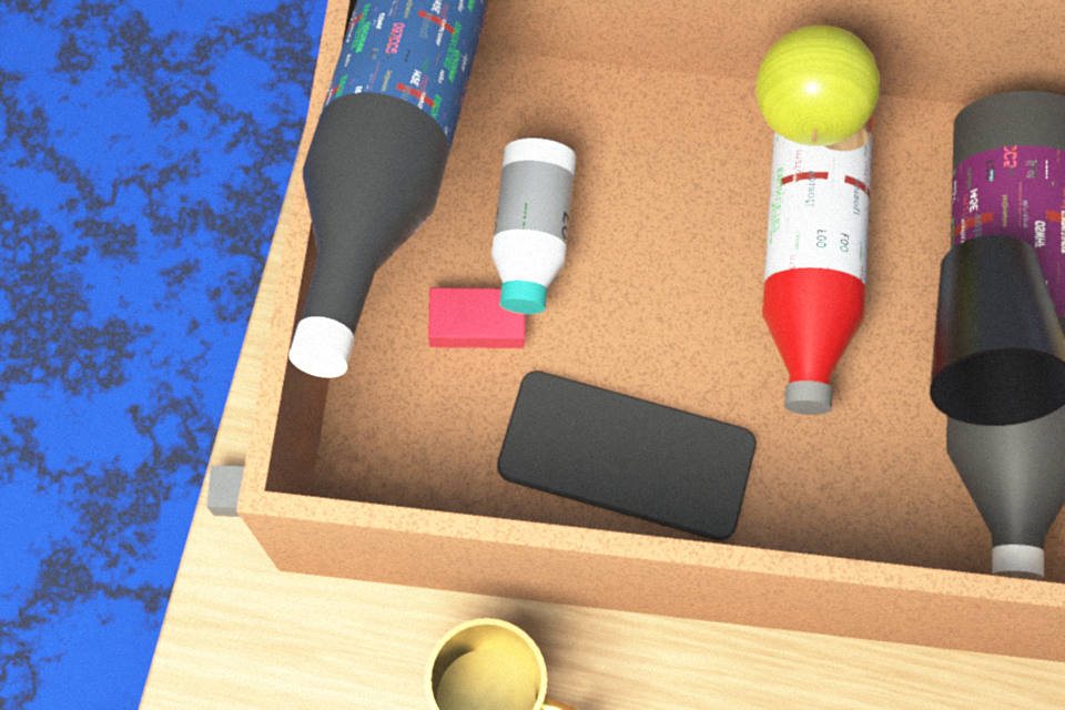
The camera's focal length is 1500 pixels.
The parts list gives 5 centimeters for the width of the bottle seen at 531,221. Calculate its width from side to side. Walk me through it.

True size ≈ 5.0 cm (your figure)
Answer: 5.0 cm
